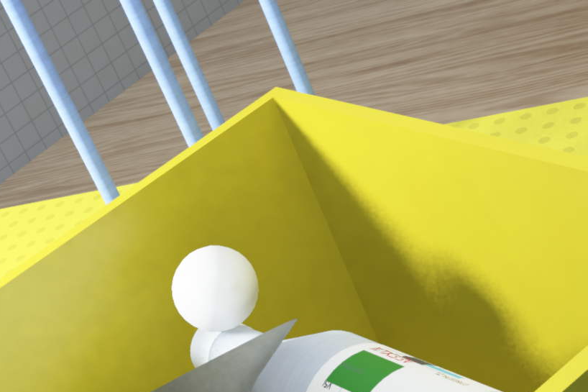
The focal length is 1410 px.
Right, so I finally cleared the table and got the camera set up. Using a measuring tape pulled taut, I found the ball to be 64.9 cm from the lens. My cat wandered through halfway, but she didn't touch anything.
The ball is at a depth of 64.9 cm.
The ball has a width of 4 cm.
